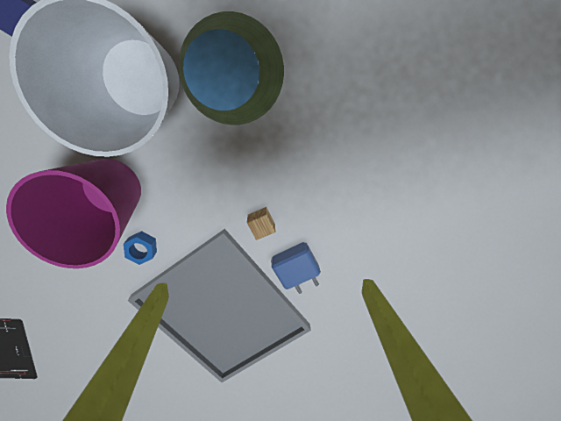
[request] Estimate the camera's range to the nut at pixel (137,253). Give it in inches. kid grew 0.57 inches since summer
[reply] 12.5 inches.
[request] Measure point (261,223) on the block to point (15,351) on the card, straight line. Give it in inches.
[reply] 12.5 inches.
